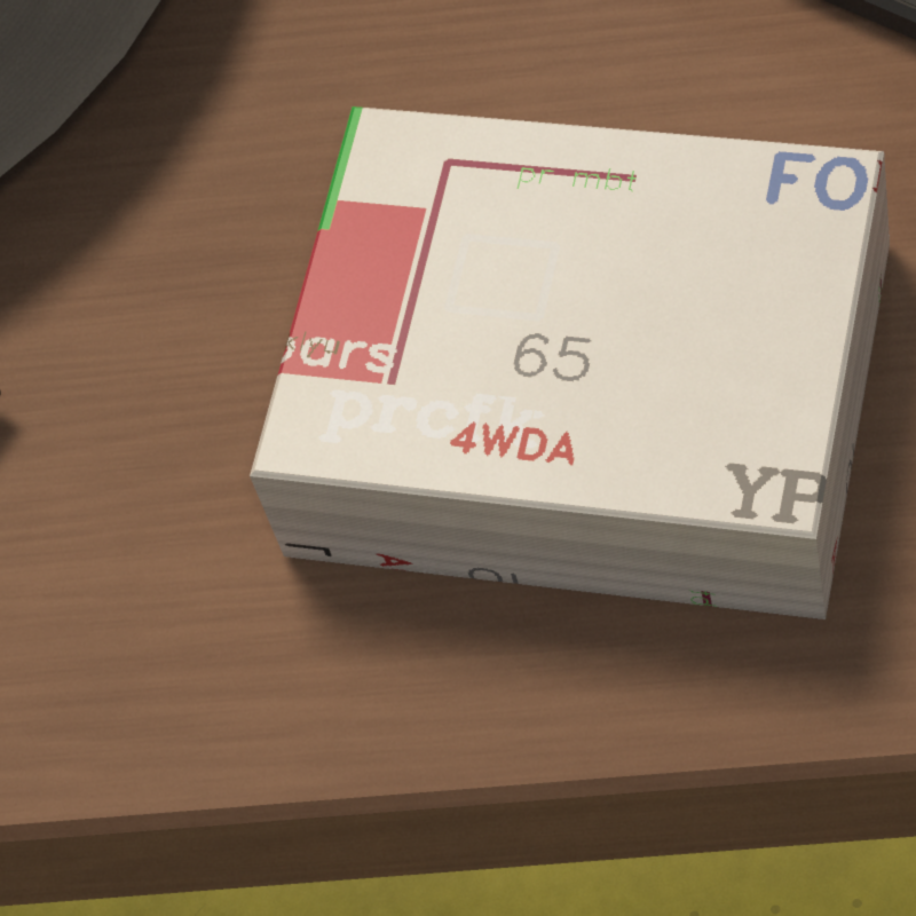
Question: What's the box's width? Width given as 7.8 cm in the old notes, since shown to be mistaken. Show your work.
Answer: Depth ≈ 50.1 cm
Edges: (293, 320), (864, 386)
Apparent span = √((864 - 293)² + (386 - 320)²) = 575 px
Focal length ≈ 3120 px
Real span = depth · apparent span / focal length = 50.1 · 575 / 3120 = 9.2 cm
